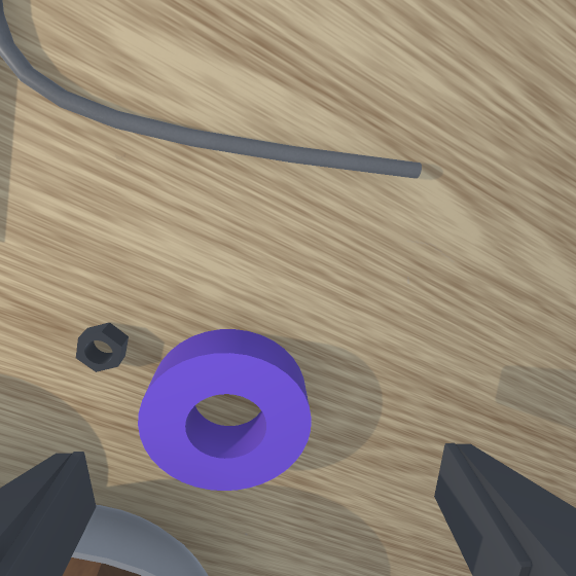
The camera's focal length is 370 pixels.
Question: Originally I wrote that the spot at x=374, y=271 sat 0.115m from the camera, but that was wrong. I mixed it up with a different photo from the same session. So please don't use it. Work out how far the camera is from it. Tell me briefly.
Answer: Depth: 0.147m.

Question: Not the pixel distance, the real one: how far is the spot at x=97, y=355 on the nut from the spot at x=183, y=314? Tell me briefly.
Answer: Just about 0.038m.

